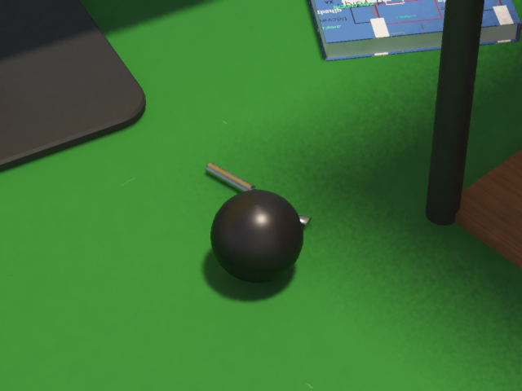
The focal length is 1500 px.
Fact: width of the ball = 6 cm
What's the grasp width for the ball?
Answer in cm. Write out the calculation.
Real size: about 6.0 cm (from the question)
So the width is 6.0 cm.
